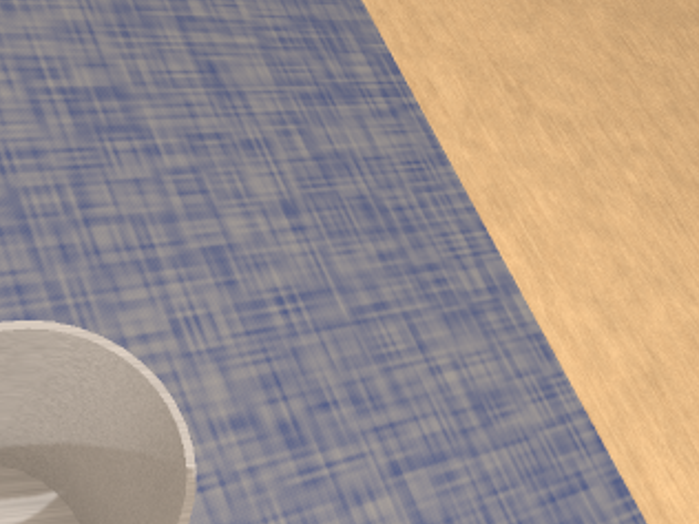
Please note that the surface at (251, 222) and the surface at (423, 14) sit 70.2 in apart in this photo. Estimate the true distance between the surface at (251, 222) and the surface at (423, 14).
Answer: Straight-line distance, the surface at (251, 222) to the surface at (423, 14): 70.2 in.
